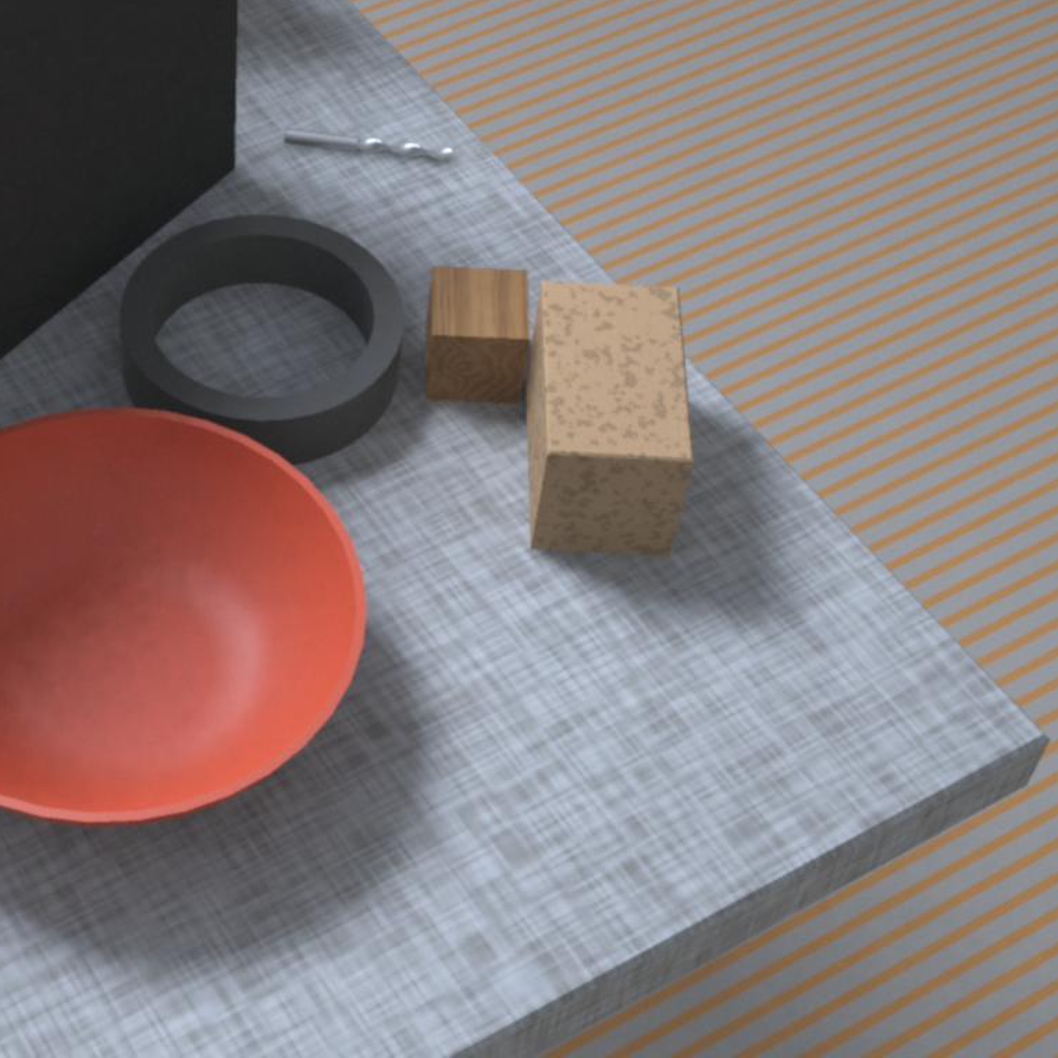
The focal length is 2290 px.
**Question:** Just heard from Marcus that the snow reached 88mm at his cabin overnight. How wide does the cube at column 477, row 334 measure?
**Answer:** approximately 34mm

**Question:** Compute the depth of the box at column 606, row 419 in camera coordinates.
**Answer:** approximately 711mm

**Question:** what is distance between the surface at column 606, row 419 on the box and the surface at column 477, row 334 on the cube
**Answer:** approximately 64mm

